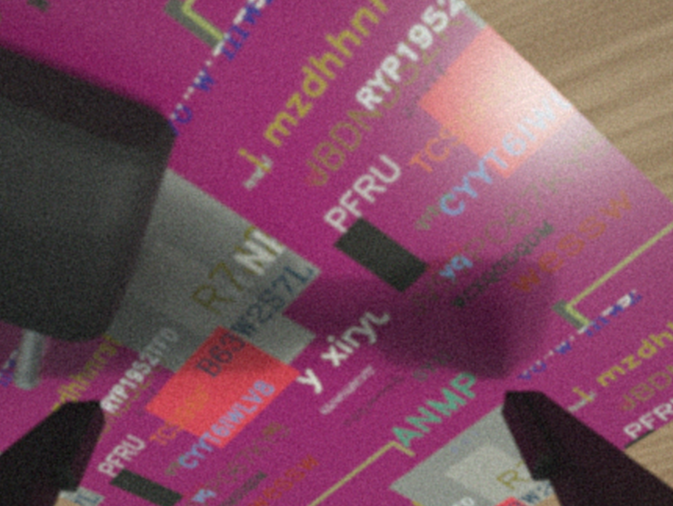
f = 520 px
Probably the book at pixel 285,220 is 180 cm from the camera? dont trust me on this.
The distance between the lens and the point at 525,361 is 9.6 cm.
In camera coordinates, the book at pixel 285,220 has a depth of 7.9 cm.
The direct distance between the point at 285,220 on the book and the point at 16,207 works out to 3.6 cm.
